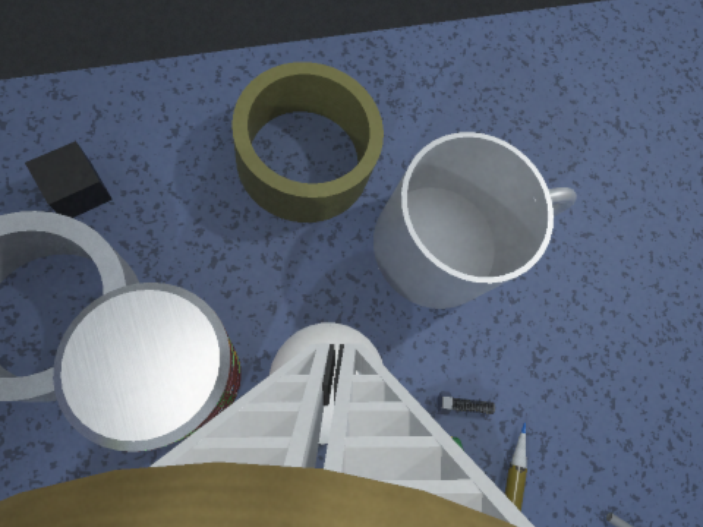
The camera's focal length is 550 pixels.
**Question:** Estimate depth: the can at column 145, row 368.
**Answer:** 22.1 centimetres

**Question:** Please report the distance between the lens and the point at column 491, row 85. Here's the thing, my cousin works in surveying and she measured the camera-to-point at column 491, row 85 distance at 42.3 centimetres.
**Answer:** 42.3 centimetres

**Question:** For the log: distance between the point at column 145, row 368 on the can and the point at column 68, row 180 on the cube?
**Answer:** 16.2 centimetres

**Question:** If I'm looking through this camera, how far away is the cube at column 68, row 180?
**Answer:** 32.5 centimetres

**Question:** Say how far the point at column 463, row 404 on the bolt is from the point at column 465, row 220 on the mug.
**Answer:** 12.7 centimetres

